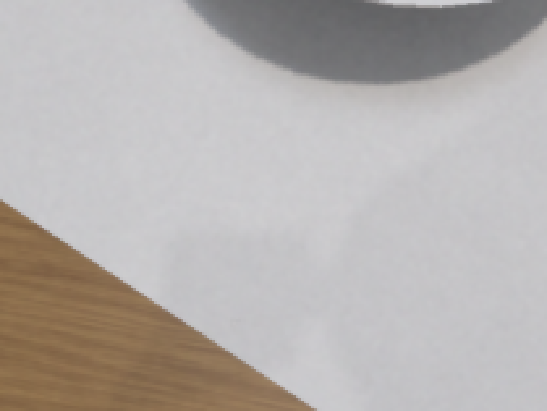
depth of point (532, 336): 0.177m
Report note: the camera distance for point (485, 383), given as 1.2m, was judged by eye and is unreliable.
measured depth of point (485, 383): 0.173m
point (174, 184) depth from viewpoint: 0.184m
